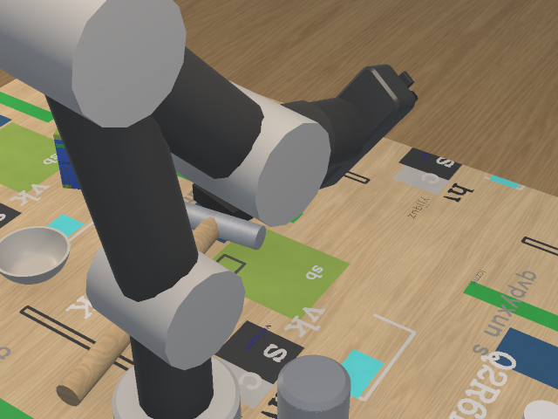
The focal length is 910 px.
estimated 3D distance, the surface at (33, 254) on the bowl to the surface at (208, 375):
0.307 m
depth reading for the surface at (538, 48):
2.796 m
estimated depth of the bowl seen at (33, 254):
0.956 m
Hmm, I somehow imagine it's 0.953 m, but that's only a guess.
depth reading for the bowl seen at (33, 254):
0.956 m
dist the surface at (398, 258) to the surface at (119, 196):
0.448 m
